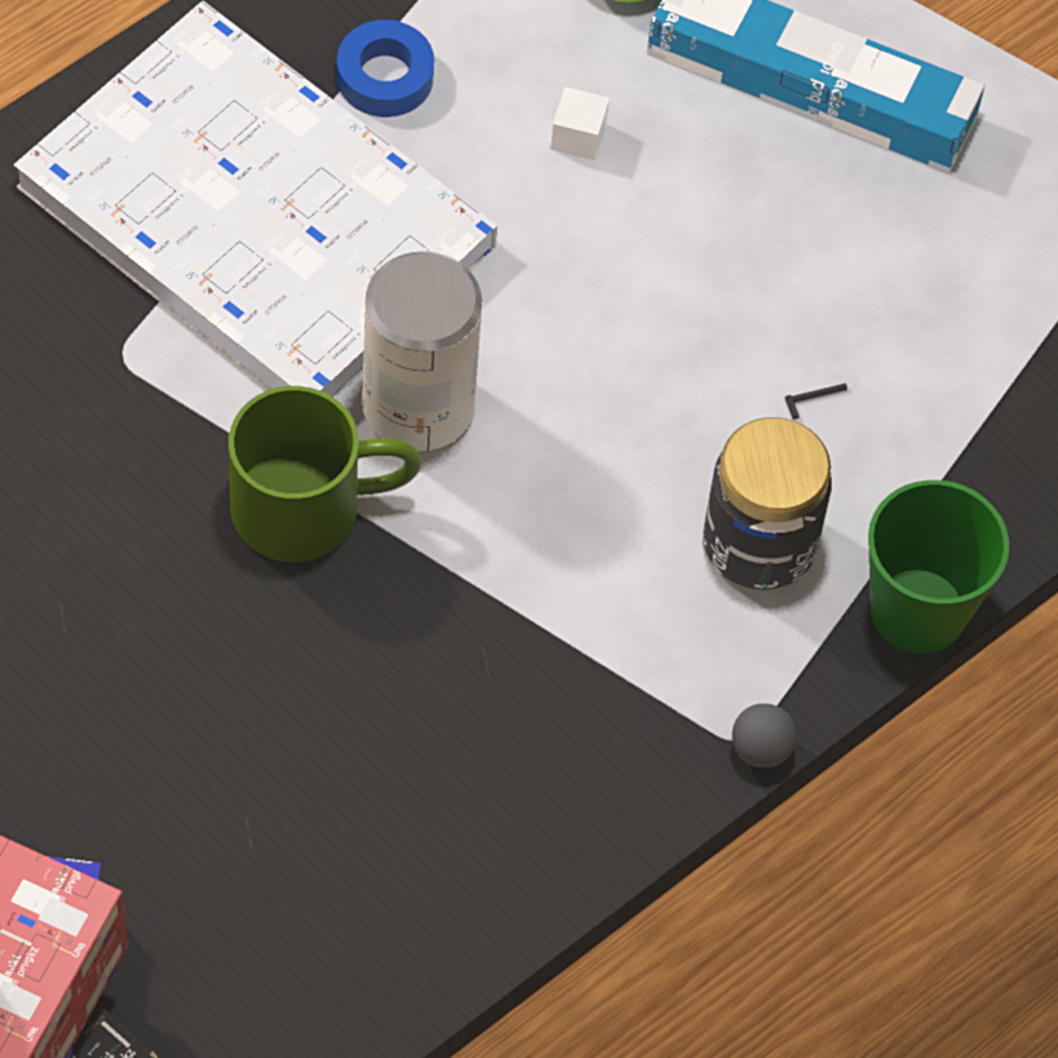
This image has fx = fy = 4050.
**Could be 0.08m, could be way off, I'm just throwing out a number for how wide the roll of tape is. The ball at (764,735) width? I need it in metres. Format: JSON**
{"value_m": 0.04}

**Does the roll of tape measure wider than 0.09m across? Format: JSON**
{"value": false}

